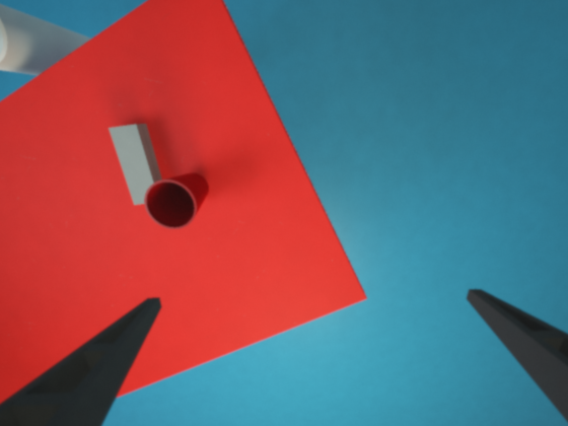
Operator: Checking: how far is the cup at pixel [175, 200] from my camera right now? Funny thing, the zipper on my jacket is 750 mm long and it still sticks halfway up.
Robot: 462 mm
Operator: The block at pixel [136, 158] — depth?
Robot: 443 mm
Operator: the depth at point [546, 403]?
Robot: 1773 mm
